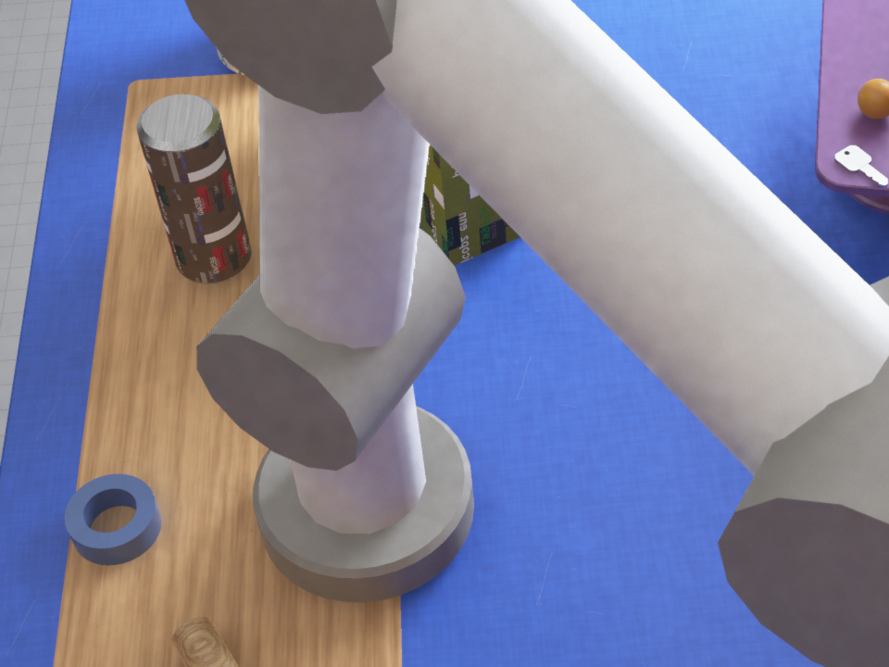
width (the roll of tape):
5.3 cm
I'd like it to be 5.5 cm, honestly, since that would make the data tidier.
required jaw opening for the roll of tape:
5.3 cm
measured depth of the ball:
109.1 cm
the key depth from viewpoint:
107.9 cm
